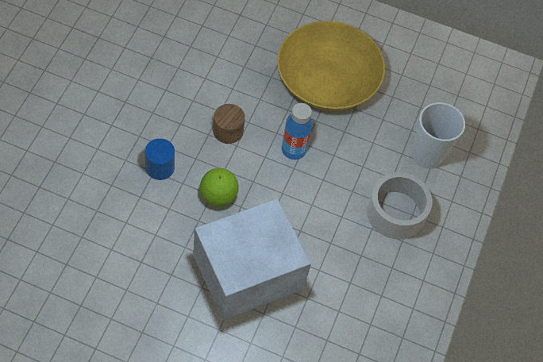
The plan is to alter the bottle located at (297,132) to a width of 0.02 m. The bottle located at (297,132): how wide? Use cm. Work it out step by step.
Depth ≈ 155.7 cm
Edges: (285, 128), (310, 133)
Apparent span = √((310 - 285)² + (133 - 128)²) = 25 px
Focal length ≈ 1000 px
Actual span = depth · apparent span / focal length = 155.7 · 25 / 1000 = 3.9 cm
